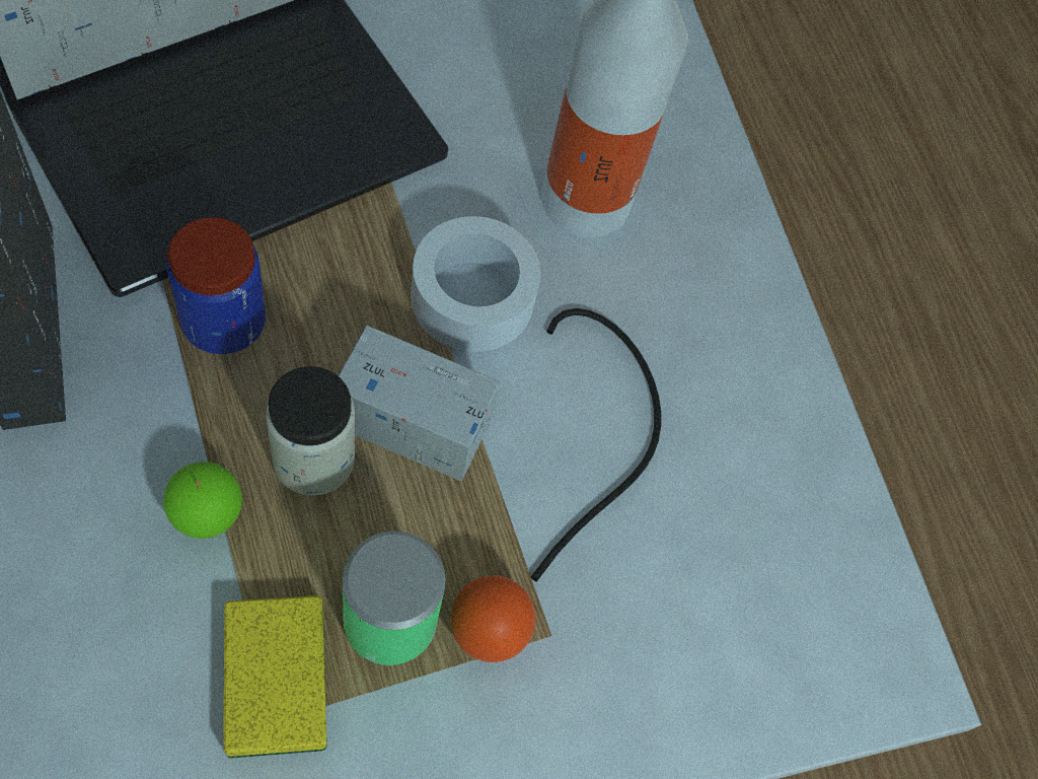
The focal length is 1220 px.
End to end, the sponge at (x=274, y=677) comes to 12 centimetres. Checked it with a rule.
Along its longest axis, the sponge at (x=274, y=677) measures 12 centimetres.
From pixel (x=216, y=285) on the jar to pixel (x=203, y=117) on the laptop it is 27.9 centimetres.
